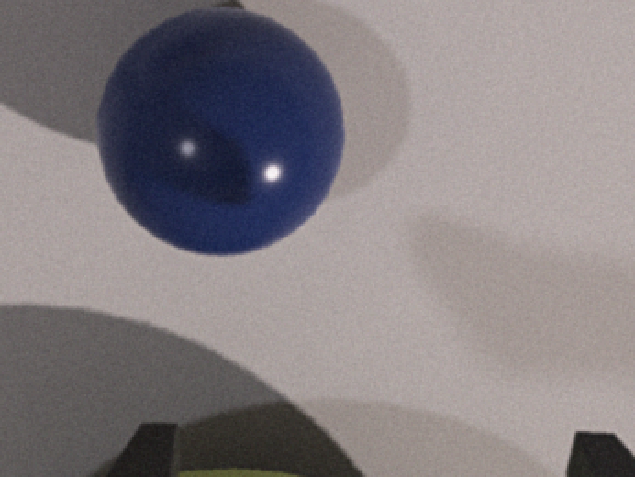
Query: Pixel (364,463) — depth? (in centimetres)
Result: 23.2
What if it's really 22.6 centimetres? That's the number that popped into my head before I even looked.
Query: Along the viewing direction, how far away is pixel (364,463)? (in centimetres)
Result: 23.2
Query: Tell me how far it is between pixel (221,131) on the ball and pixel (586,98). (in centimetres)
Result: 7.5
